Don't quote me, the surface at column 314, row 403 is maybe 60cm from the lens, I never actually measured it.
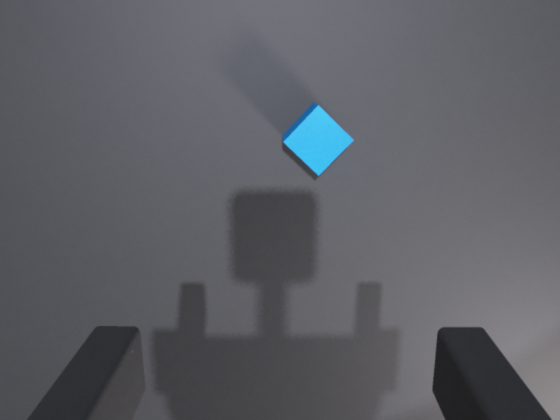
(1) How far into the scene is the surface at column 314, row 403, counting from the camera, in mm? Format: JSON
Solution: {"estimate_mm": 278}
